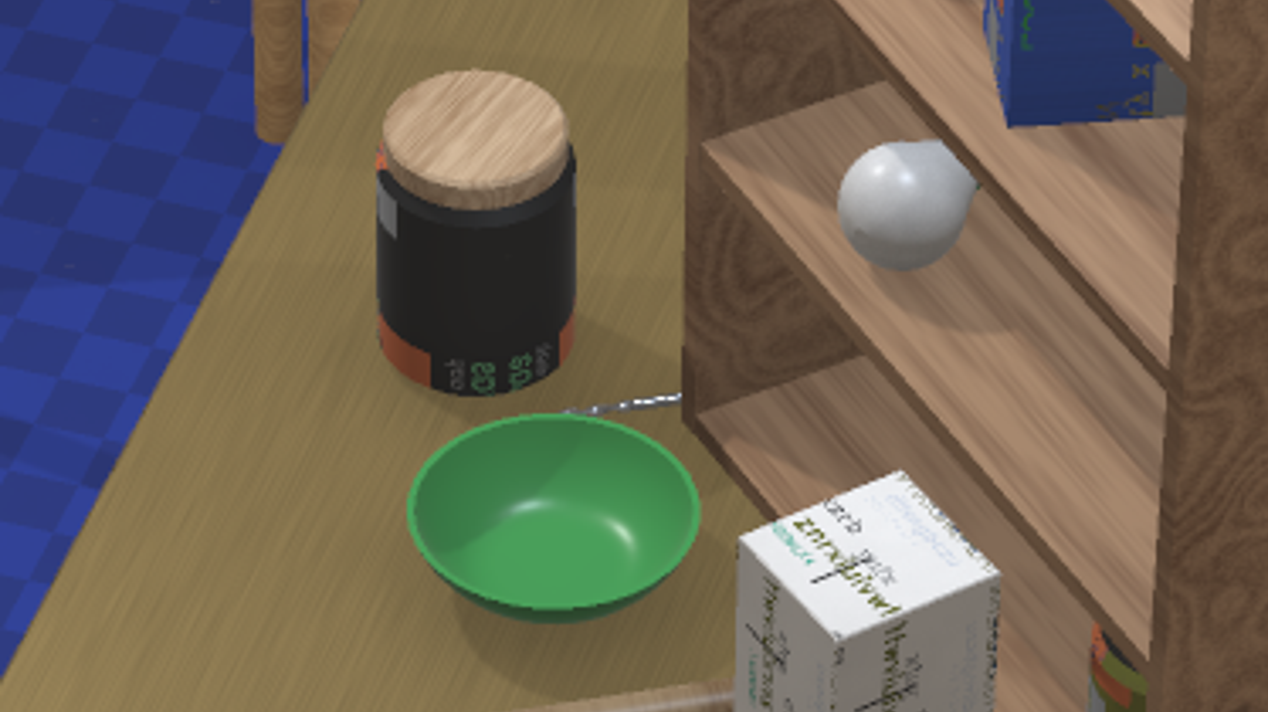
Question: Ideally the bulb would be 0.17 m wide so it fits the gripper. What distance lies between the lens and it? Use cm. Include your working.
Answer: Actual span ≈ 5.1 cm
Opposite edges: (858, 251), (952, 158)
Span in pixels = sqrt((952 - 858)^2 + (251 - 158)^2) = 132 px
Focal length ≈ 9030 px
Depth = focal length * actual span / span in pixels = 9030 * 5.1 / 132 = 348.9 cm
